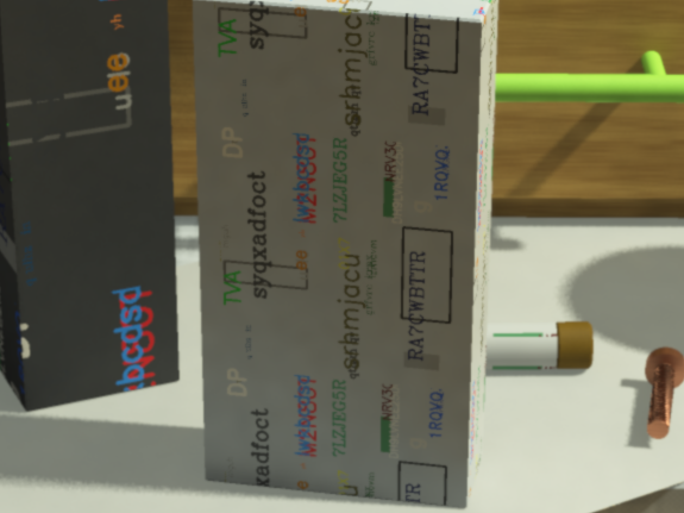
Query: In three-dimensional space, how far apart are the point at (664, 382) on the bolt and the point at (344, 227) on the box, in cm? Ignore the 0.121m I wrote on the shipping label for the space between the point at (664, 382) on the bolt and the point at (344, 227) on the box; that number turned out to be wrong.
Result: 15.8
